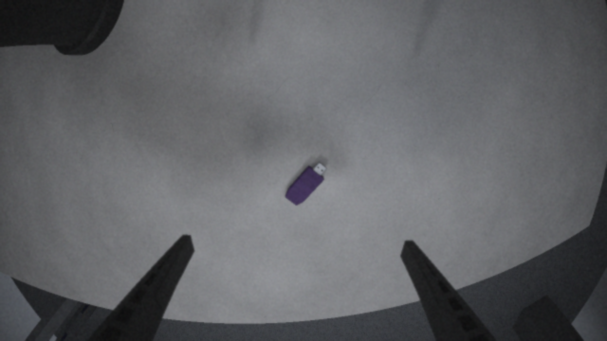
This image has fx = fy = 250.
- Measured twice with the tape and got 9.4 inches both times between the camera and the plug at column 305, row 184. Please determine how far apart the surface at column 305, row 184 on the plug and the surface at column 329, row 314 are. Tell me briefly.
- It comes to 8.2 inches.
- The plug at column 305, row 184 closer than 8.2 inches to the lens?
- nope
